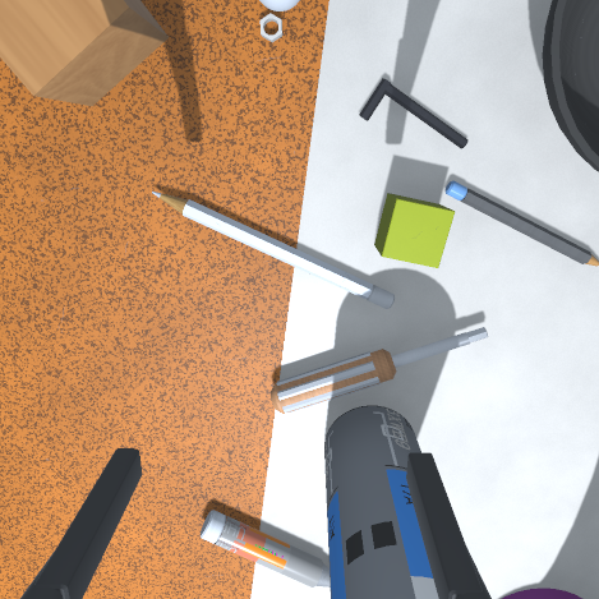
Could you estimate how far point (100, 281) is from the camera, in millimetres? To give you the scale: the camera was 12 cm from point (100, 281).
The depth is 120 mm.
